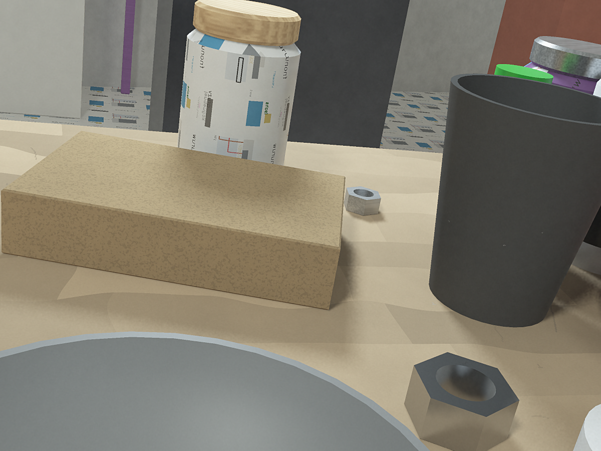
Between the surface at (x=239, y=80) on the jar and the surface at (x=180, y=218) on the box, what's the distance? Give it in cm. 10.8
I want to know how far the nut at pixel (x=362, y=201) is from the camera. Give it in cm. 42.6
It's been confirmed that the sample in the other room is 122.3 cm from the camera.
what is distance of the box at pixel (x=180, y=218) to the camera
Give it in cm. 31.1
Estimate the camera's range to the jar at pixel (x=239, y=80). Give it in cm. 38.8
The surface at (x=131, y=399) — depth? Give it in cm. 21.6
